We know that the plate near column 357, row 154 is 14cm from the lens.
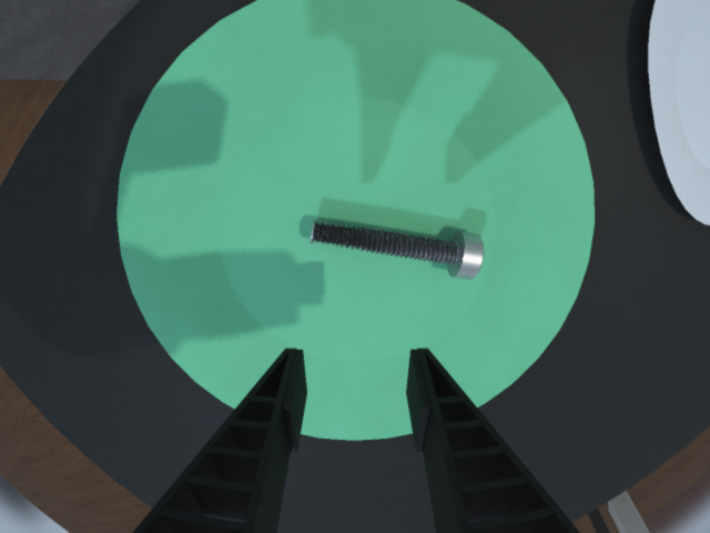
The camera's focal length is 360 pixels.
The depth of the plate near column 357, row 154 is 14cm.
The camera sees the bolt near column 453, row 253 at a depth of 14.3cm.
